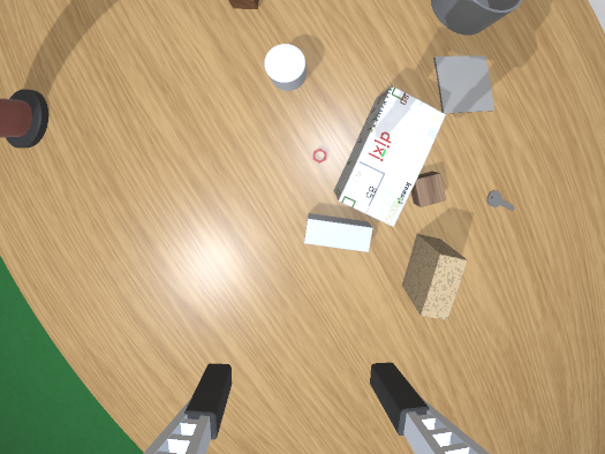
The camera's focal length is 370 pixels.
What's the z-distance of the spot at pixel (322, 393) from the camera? 0.513 metres.
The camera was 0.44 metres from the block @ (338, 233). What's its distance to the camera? 0.44 metres.
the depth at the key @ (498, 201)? 0.459 metres.
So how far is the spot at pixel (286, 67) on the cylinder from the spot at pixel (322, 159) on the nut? 0.127 metres.
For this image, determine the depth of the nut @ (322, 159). 0.459 metres.
